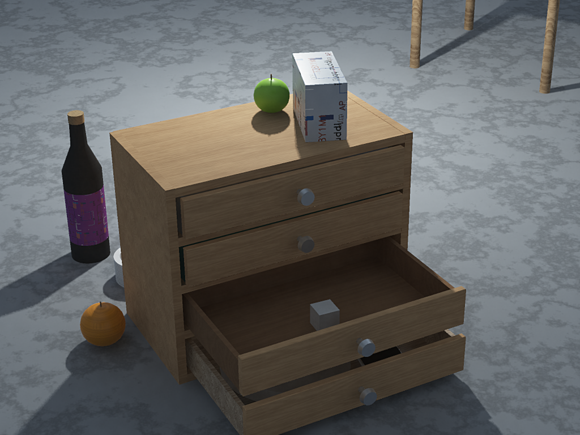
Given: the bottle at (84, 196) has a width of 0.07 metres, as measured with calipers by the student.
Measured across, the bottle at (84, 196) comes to 0.07 metres.
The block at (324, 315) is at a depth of 1.63 metres.
